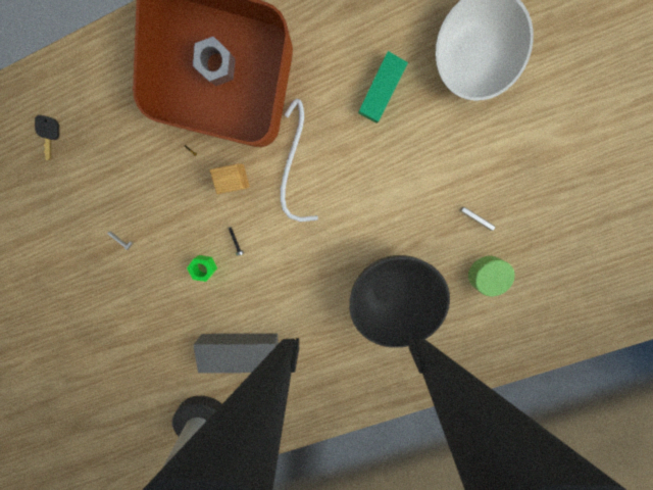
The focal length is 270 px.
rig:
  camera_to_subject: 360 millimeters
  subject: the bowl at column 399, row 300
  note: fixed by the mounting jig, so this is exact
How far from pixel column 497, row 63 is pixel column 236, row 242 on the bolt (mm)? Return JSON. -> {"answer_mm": 347}
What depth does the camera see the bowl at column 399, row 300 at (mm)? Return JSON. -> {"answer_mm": 360}
